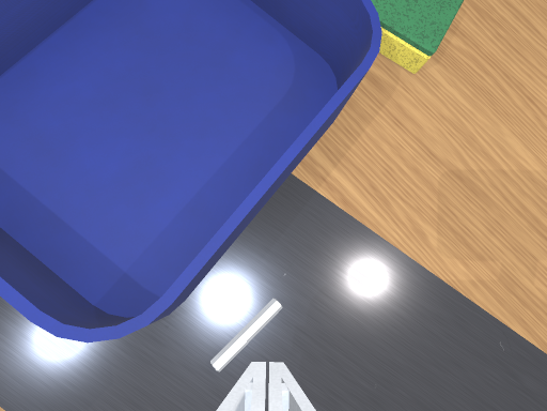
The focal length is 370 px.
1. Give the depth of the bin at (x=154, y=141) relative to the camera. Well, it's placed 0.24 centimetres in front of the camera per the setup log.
I think there's been a mix-up: it looks like 24.2 centimetres, not 0.24 centimetres.
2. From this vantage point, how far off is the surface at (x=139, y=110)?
Close to 24.5 centimetres.
